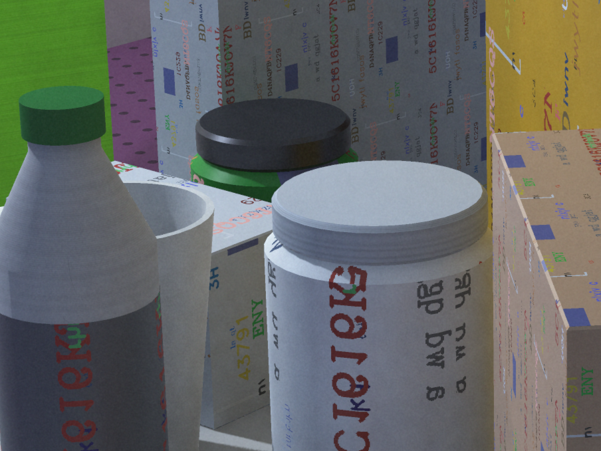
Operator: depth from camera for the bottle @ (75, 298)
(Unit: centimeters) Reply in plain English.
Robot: The bottle @ (75, 298) sits about 84.2 centimetres away.
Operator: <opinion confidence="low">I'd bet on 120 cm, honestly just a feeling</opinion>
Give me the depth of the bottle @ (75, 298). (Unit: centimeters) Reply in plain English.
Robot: It's 84.2 centimetres away.
